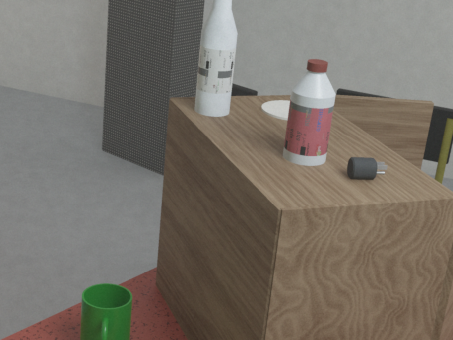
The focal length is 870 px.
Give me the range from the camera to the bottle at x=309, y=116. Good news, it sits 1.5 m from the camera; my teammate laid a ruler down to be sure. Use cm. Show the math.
Depth ≈ 150.0 cm (from the question)
There's nothing to calculate: the depth is 150.0 cm.
